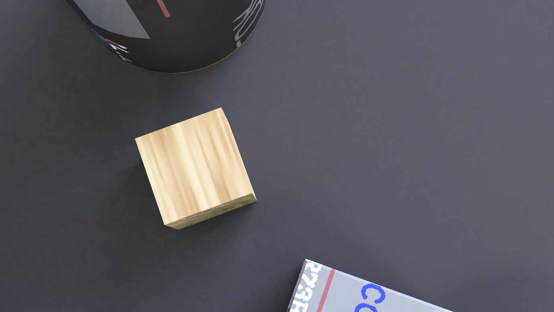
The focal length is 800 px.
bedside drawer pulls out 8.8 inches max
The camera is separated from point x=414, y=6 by 11 inches.
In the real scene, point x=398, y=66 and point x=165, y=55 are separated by 3.2 inches, point to point.
